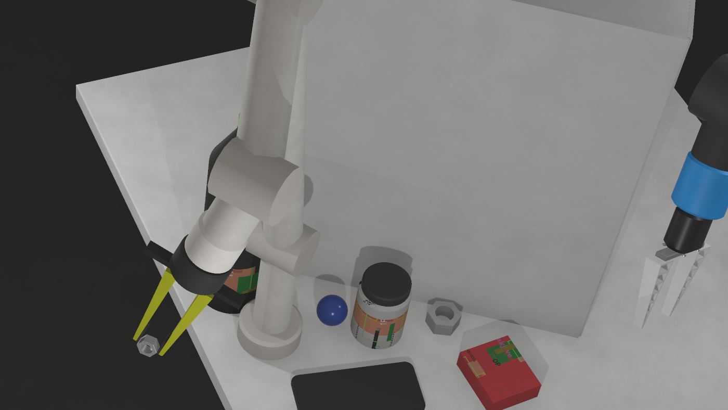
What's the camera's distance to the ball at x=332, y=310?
~2.14 m.
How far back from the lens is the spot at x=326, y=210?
~2.12 m.
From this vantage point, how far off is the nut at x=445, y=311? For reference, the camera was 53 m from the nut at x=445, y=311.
I think there's been a mix-up: it looks like 2.2 m, not 53 m.
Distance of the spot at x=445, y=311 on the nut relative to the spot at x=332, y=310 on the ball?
~0.16 m.
